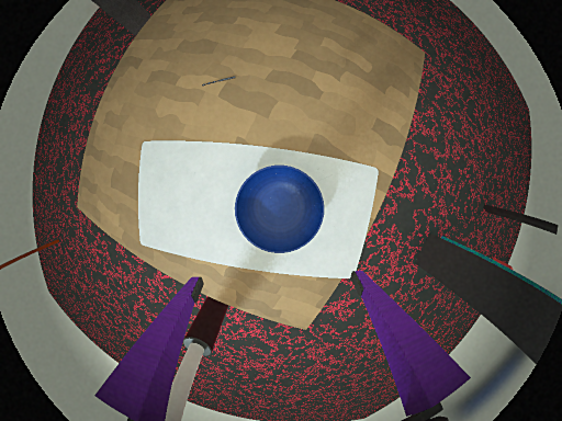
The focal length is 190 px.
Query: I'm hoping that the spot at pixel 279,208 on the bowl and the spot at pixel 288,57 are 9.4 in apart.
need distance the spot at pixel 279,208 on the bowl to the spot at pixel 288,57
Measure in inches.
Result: 12.2
